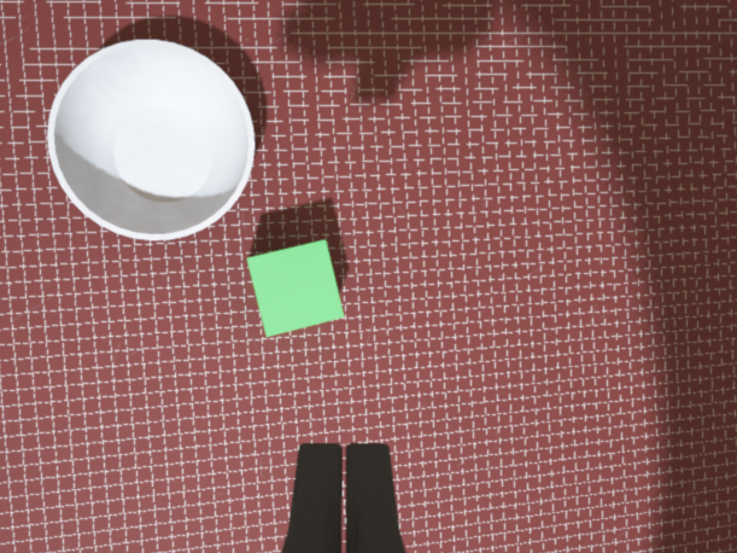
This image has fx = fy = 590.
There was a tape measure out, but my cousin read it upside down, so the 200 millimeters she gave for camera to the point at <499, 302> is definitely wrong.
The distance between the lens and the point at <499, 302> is 390 millimeters.
